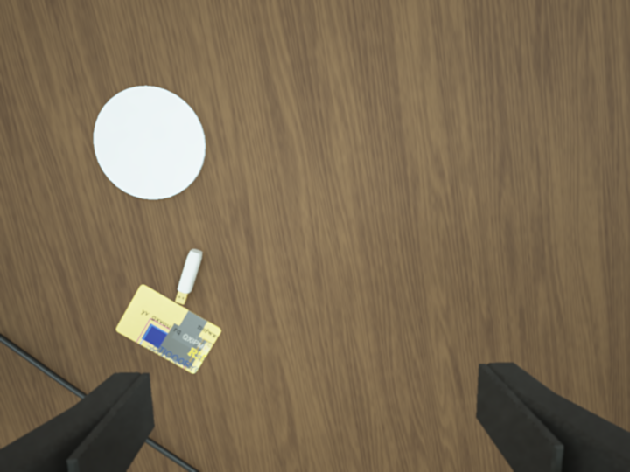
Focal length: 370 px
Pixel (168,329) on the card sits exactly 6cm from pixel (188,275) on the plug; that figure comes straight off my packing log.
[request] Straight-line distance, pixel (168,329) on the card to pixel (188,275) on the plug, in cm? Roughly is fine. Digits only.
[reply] 6
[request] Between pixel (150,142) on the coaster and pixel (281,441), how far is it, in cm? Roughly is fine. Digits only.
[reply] 30
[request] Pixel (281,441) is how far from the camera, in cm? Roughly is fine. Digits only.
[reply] 35
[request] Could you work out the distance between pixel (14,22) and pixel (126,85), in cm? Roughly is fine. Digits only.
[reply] 10
